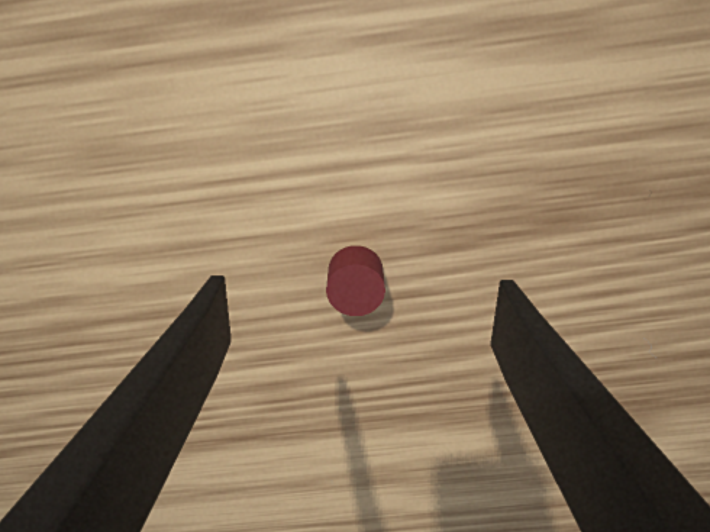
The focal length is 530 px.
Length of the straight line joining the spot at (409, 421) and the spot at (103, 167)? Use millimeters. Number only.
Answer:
214
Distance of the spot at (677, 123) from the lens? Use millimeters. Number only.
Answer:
239
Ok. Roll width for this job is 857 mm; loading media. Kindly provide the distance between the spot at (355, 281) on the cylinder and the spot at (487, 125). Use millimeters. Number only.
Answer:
93
